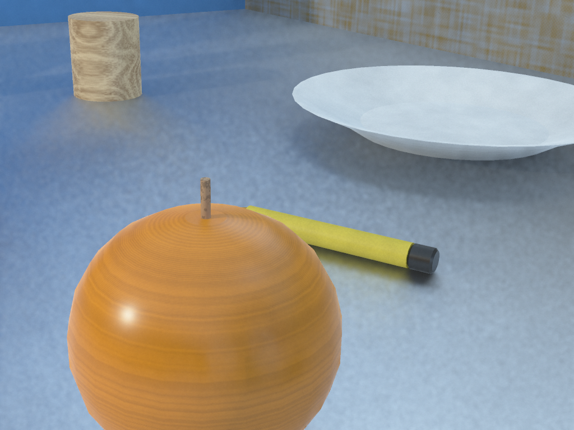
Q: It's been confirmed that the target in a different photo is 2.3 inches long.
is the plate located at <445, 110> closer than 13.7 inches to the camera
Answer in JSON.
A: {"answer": false}
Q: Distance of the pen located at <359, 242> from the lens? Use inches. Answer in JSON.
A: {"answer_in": 12.9}
